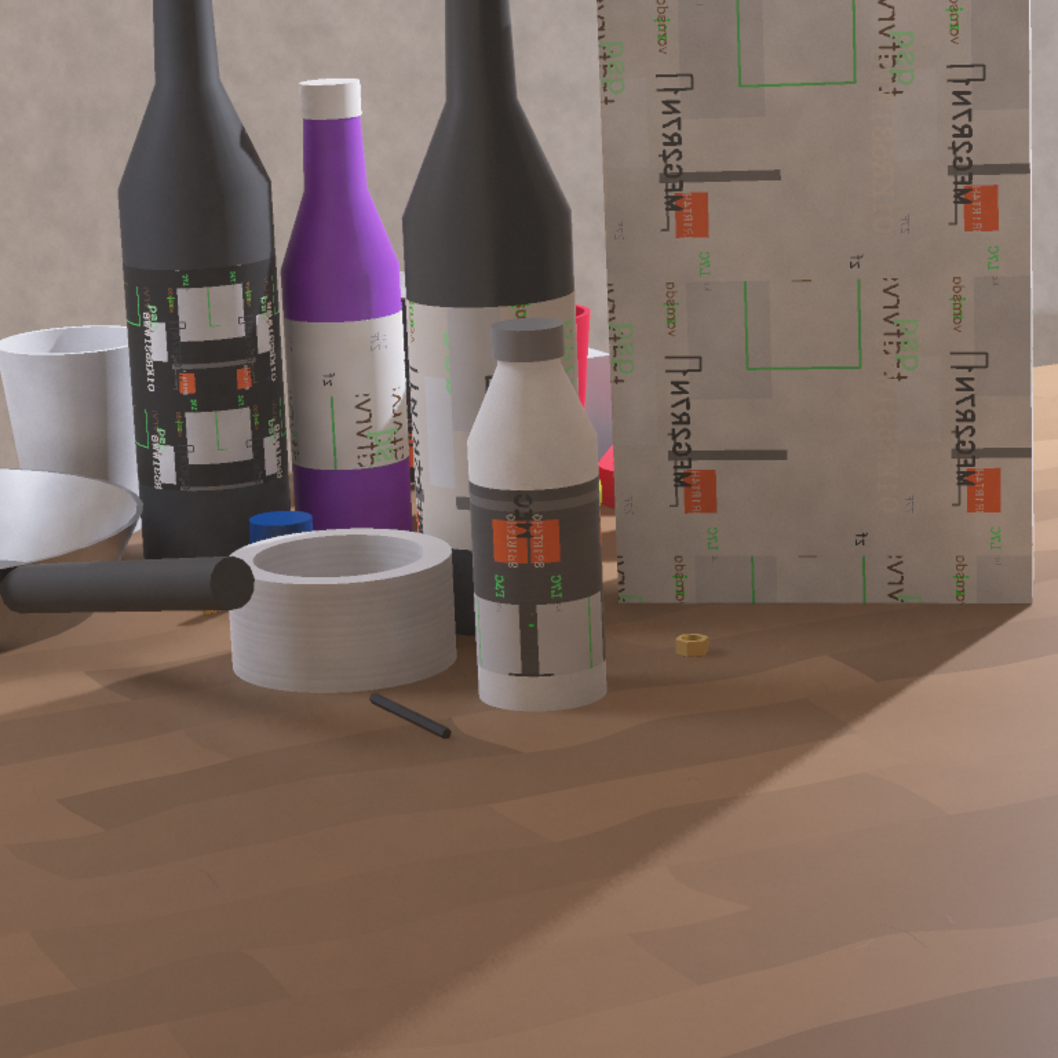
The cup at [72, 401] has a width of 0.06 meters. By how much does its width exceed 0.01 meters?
0.05 meters

